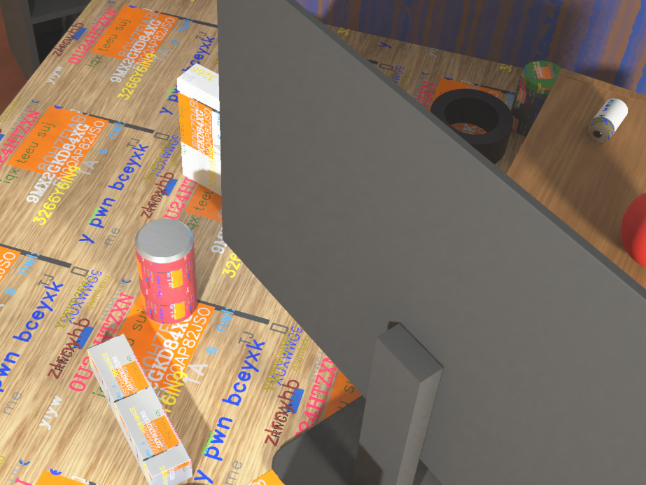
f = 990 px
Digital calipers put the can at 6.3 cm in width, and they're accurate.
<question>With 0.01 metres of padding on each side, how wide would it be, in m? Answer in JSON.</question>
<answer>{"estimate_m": 0.083}</answer>
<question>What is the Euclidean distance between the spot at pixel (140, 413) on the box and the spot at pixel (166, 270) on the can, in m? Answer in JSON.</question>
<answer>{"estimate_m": 0.158}</answer>
